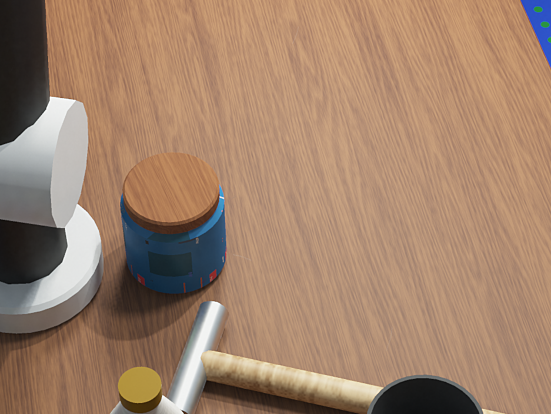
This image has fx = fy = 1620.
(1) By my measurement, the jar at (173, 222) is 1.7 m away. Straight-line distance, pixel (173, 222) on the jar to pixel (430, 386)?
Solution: I get 0.33 m.
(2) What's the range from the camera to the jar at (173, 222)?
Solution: 1.7 m.
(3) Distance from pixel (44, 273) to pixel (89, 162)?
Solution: I get 0.21 m.
